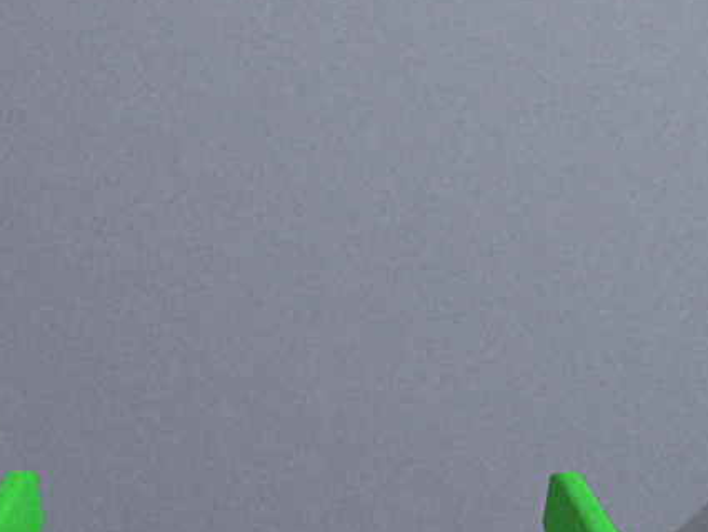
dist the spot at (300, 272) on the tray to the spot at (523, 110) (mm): 73
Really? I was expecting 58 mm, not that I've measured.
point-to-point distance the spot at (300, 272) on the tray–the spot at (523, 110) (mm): 73
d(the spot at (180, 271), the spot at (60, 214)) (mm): 36
